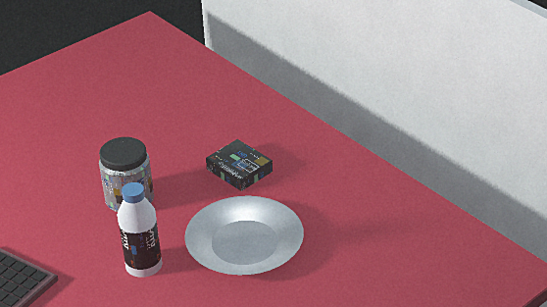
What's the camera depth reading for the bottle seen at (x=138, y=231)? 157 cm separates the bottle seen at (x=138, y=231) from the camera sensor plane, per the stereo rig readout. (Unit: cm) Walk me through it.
Distance ≈ 157.0 cm (as stated)
Answer: 157.0 cm
